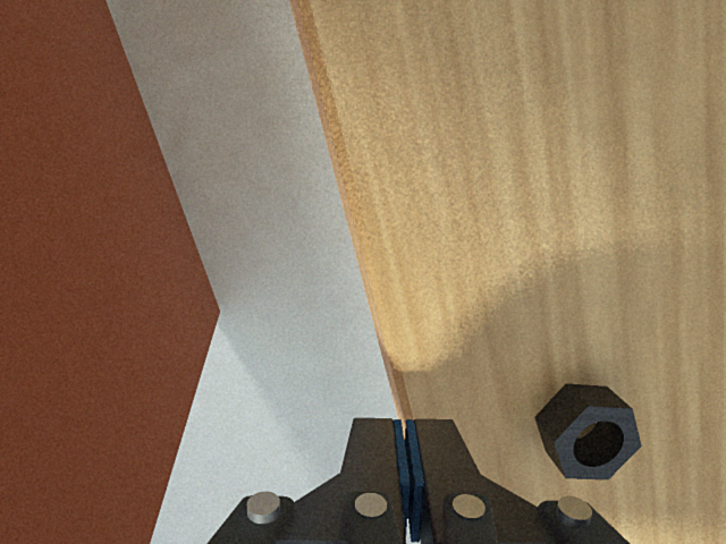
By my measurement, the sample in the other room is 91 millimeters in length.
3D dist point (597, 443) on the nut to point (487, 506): 66 millimeters.
